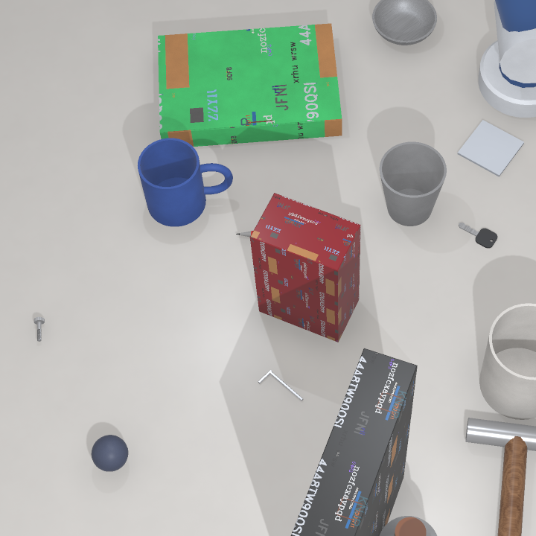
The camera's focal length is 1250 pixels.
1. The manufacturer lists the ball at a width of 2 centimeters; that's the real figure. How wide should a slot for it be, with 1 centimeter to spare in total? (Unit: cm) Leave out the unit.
3
